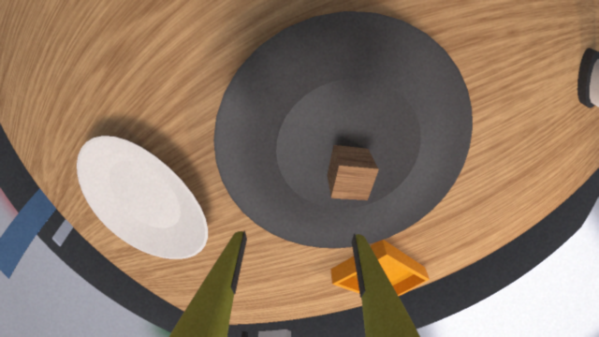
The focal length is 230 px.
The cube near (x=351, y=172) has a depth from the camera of 0.156 metres.
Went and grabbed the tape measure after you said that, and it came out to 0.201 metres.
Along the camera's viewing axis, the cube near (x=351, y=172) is 0.201 metres out.
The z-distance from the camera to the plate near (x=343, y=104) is 0.204 metres.
